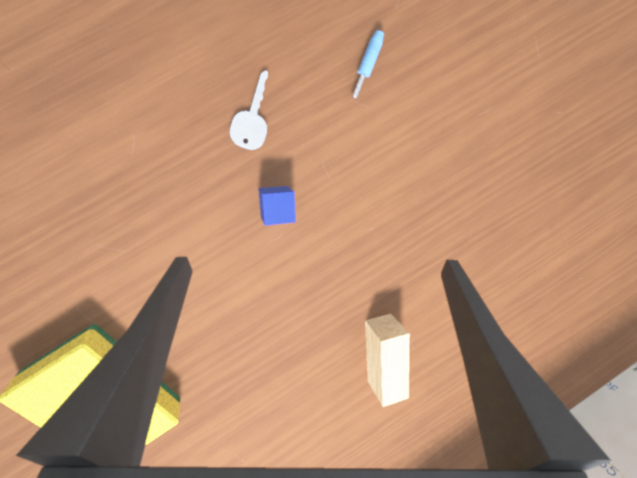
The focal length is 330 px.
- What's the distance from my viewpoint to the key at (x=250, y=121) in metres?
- approximately 0.236 meters
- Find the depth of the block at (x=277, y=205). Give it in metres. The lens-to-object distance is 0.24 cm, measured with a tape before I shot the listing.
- That 0.24 cm doesn't fit this picture. I'd estimate 0.241 meters.
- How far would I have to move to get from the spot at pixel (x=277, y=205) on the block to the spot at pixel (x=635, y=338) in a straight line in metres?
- approximately 0.598 meters
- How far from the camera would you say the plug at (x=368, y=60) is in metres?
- approximately 0.241 meters
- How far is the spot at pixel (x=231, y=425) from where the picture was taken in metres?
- approximately 0.326 meters
